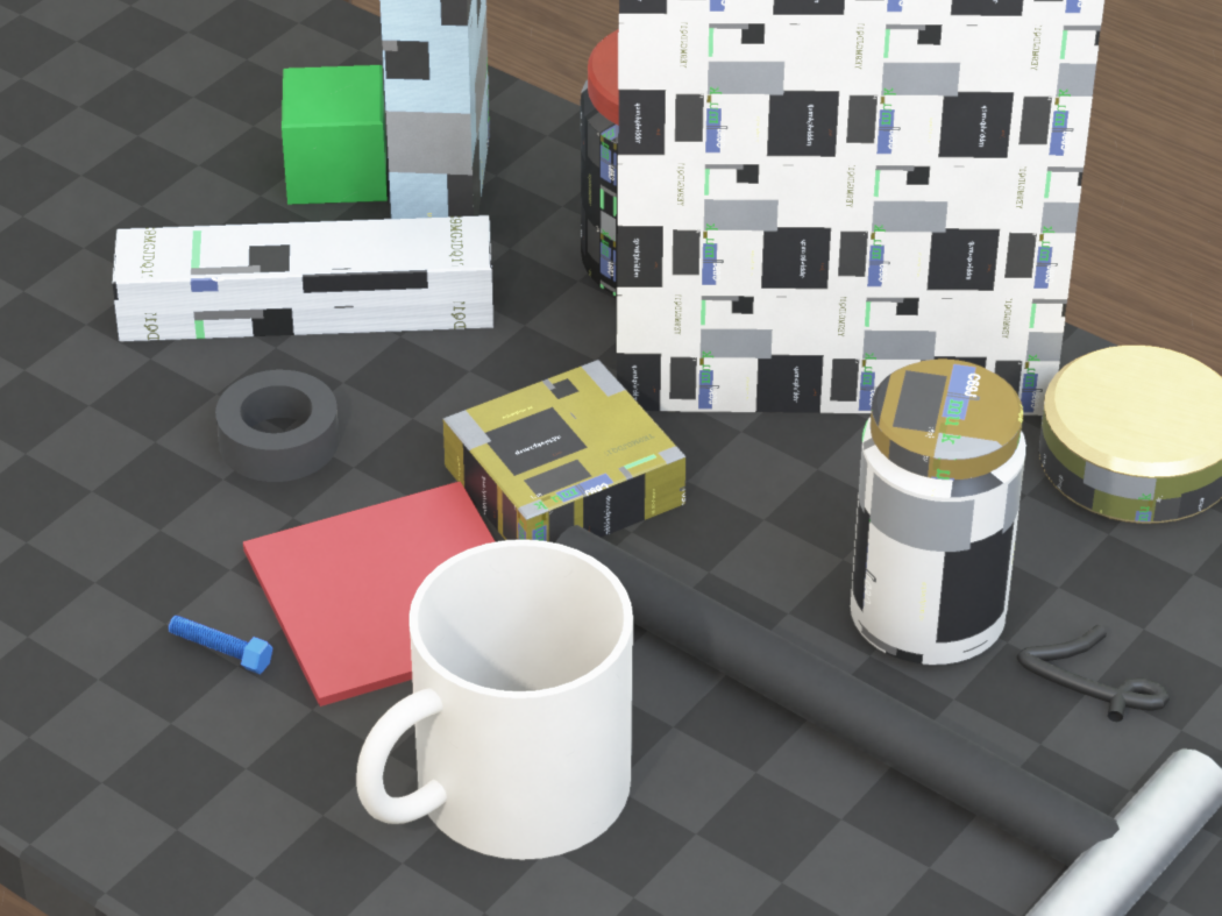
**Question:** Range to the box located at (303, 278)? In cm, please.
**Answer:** 150 cm, roughly.

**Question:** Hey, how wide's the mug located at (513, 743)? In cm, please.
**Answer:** My estimate is 9 cm.

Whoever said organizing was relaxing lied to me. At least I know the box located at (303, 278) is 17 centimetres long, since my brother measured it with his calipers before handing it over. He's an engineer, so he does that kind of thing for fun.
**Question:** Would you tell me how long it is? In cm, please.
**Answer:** 17 cm end to end.

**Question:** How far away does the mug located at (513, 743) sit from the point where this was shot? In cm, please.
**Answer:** The camera is 122 cm from the mug located at (513, 743).

